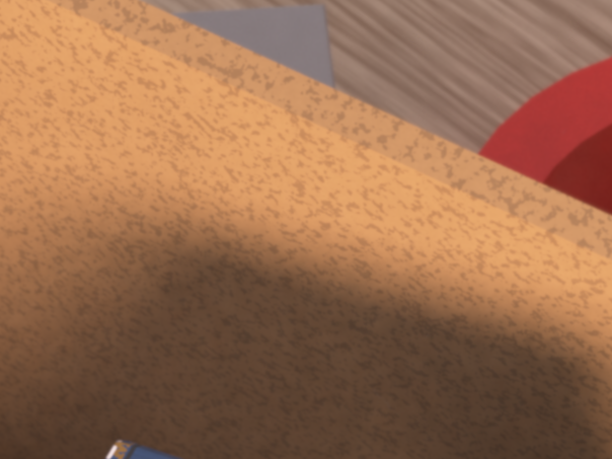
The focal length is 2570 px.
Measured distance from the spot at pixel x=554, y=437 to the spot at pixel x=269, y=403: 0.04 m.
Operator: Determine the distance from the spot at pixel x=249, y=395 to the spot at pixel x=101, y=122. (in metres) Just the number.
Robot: 0.05
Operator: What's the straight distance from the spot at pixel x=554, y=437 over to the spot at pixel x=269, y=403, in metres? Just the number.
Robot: 0.04
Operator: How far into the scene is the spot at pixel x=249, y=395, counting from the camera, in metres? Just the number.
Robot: 0.29
